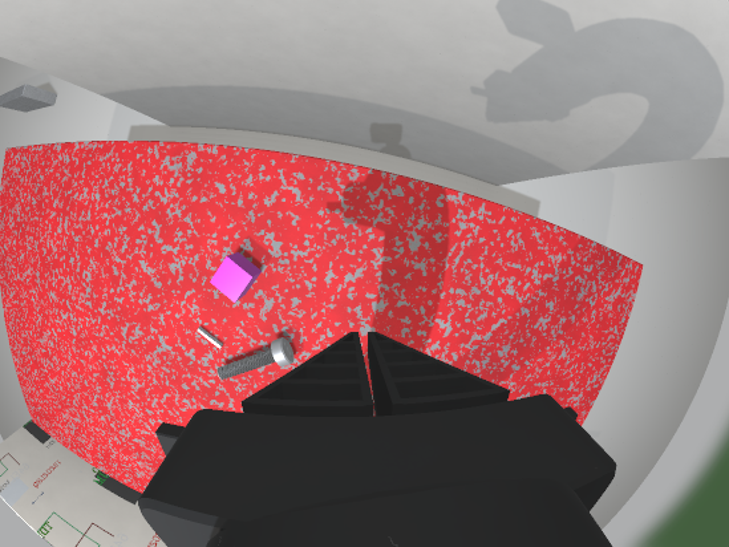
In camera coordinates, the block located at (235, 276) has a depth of 33.1 cm.
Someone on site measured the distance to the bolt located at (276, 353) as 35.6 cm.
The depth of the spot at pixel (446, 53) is 35.8 cm.
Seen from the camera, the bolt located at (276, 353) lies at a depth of 35.6 cm.
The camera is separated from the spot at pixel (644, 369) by 146.7 cm.
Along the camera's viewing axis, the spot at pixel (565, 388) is 44.4 cm out.
